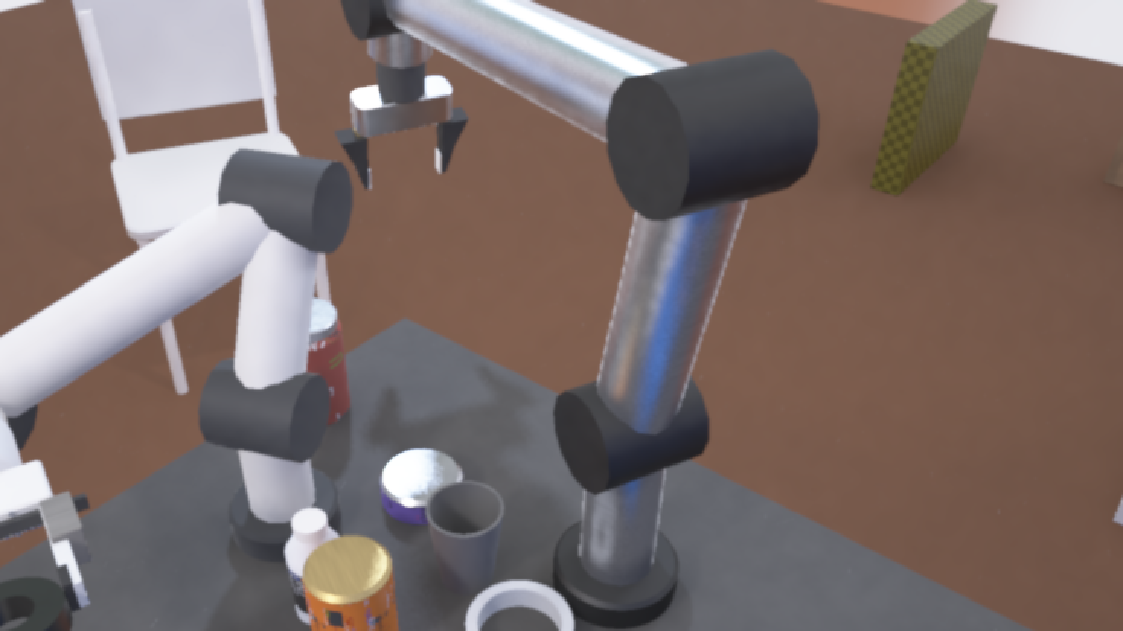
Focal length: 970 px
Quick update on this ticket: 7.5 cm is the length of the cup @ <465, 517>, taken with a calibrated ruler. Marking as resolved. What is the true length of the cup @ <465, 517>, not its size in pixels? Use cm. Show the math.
Actual size ≈ 7.5 cm (your figure)
So the length is 7.5 cm.
